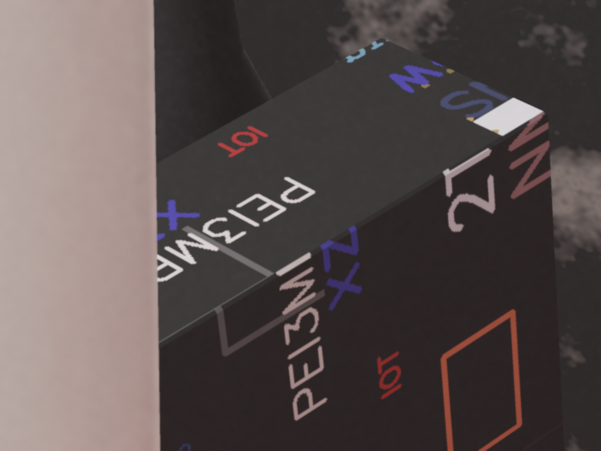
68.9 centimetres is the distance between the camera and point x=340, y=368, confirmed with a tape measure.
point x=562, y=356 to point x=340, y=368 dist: 64.7 centimetres.
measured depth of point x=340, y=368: 68.9 centimetres.
